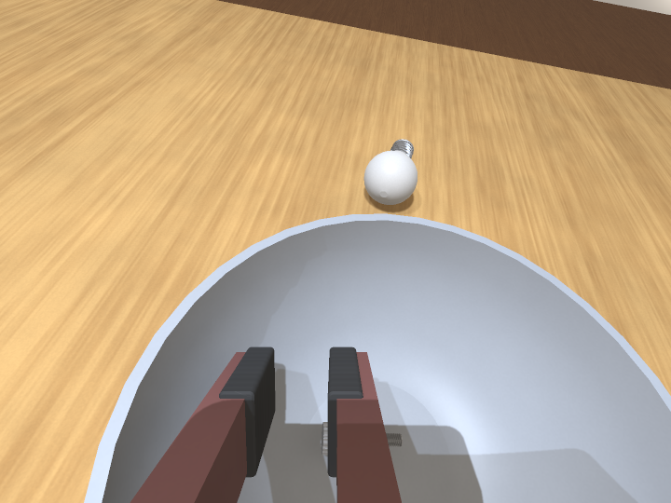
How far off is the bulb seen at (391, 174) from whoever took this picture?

Roughly 17 centimetres.

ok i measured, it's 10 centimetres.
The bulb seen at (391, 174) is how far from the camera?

The stated value is 10 centimetres.

